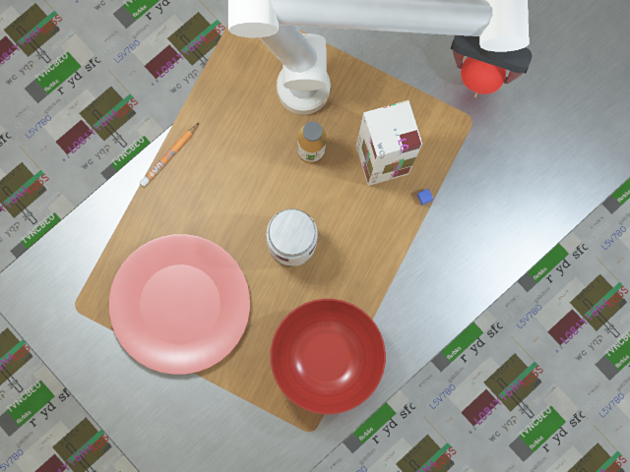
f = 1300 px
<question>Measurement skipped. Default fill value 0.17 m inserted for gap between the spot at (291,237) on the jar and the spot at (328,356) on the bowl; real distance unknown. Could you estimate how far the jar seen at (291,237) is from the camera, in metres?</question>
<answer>The camera is 2.02 m from the jar seen at (291,237).</answer>
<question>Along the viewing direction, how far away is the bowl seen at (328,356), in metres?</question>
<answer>2.1 m or so.</answer>
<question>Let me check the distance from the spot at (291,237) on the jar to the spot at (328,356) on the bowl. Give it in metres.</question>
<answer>Around 0.22 m.</answer>
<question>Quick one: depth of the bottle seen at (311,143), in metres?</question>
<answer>It's roughly 2.04 m from the lens.</answer>
